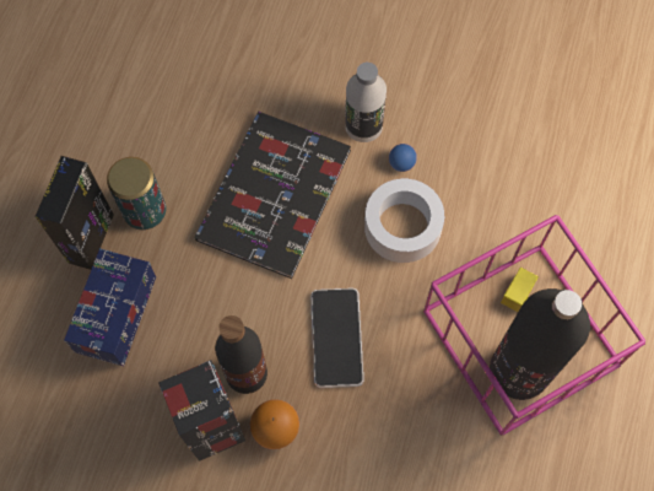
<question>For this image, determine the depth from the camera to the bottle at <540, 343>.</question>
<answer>1181 millimeters</answer>
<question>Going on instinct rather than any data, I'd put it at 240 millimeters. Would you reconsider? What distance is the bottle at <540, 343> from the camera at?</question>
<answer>1181 millimeters</answer>
